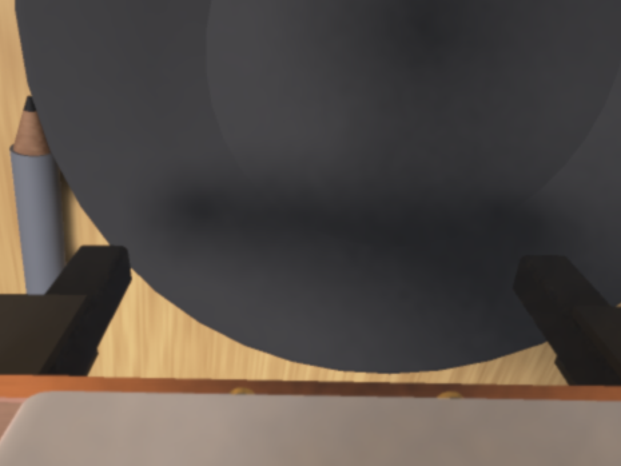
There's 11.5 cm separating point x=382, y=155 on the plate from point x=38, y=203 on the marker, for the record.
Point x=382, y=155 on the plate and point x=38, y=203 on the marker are 11.5 cm apart.
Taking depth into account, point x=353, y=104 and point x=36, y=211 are 11 cm apart.
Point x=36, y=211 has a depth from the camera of 16.6 cm.
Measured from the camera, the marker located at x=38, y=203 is 16.5 cm away.
